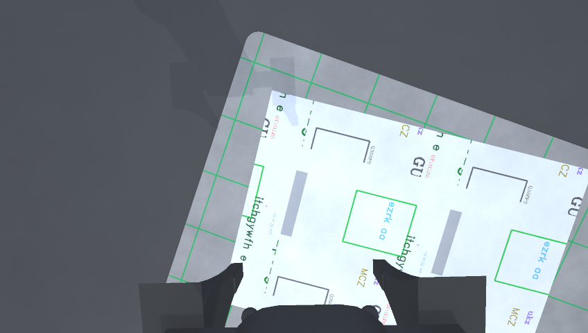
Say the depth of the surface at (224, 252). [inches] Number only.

9.5

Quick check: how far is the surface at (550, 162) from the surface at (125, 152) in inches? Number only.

15.4

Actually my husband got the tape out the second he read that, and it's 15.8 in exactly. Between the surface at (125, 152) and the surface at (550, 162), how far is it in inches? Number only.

15.8

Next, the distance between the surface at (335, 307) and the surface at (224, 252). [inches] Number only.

7.9

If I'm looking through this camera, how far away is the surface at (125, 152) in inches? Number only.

9.6

